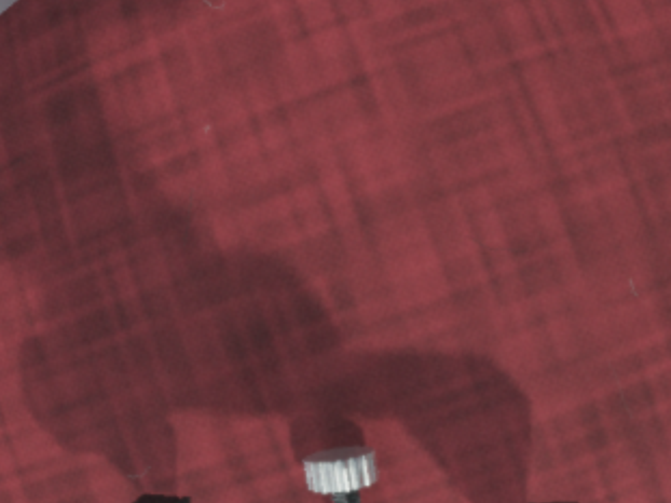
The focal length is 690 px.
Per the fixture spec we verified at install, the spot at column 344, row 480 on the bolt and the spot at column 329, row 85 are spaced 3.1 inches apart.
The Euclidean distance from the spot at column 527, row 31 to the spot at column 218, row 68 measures 2.6 inches.
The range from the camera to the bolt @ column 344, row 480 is 4.8 inches.
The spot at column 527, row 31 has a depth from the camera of 5.4 inches.
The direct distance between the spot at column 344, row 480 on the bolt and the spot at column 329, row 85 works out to 3.1 inches.
